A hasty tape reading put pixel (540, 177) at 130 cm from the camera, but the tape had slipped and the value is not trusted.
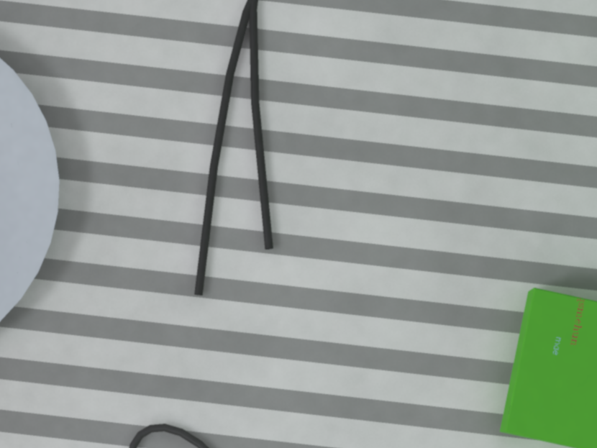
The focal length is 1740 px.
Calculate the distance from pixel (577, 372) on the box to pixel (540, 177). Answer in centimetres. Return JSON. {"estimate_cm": 12.2}
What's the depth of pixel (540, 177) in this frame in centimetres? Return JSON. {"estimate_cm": 104.3}
